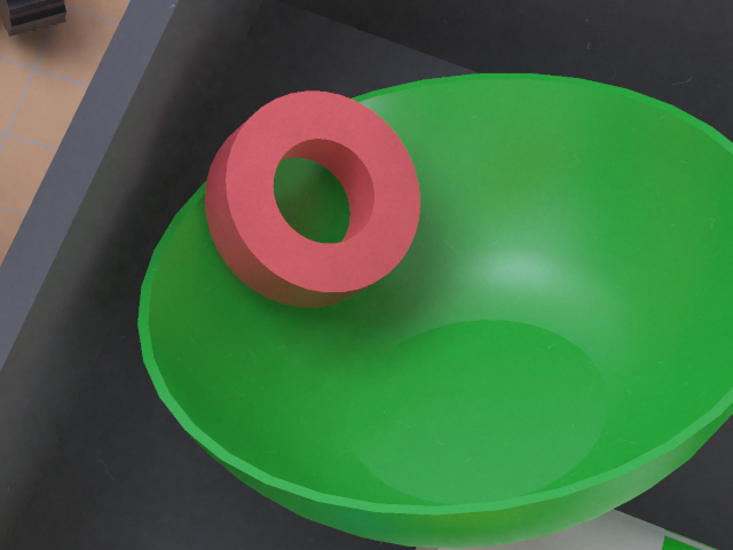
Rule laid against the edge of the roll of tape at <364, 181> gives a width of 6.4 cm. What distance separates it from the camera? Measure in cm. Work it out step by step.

Physical span: about 6.4 cm (from the question)
Edge pixels: (224, 257), (400, 140)
Span in the image = sqrt((400 - 224)^2 + (257 - 140)^2) = 211 px
Focal length: about 2310 px
Depth = focal length * physical span / span in the image = 2310 * 6.4 / 211 = 70.1 cm
